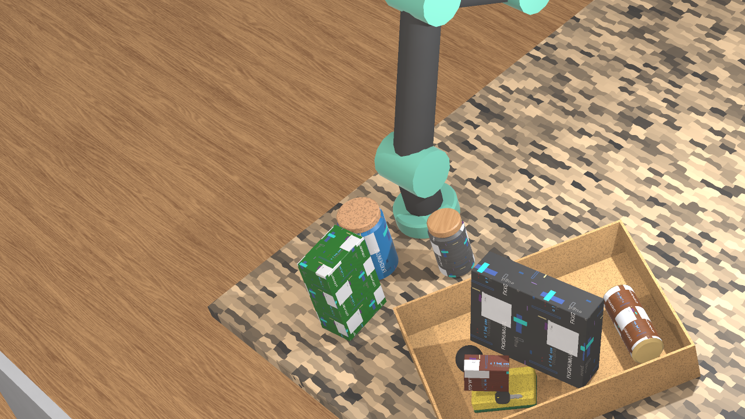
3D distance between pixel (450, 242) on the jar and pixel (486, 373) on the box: 29 cm
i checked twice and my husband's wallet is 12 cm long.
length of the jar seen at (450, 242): 12 cm
